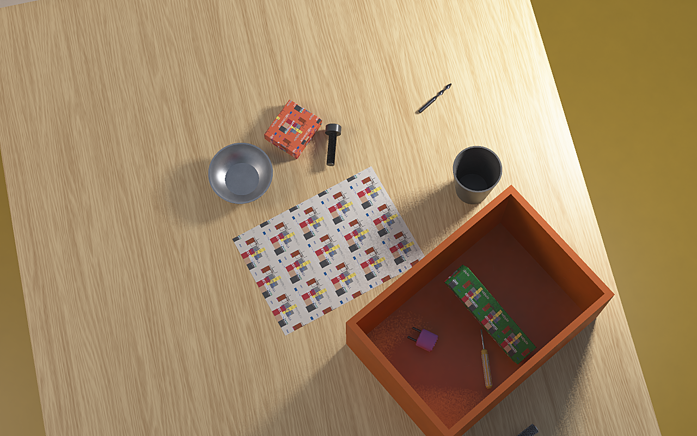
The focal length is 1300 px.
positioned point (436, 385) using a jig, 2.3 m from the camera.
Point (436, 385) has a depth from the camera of 2.3 m.
